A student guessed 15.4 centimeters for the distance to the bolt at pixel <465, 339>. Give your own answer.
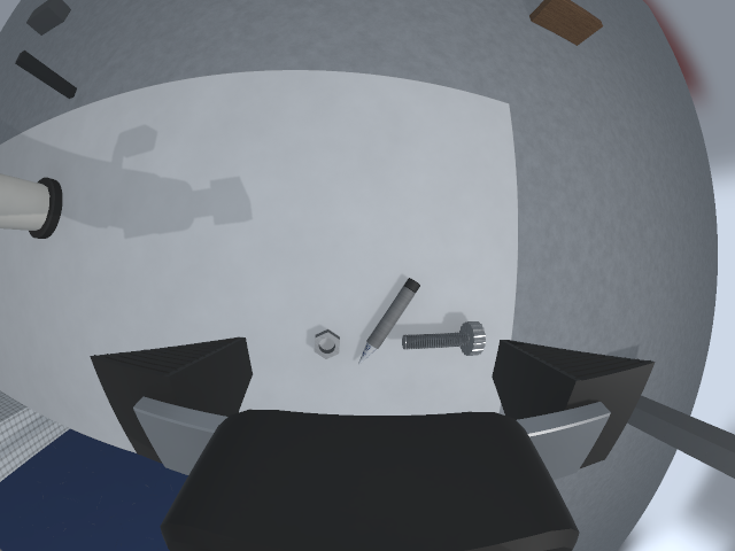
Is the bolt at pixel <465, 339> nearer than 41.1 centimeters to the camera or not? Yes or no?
yes

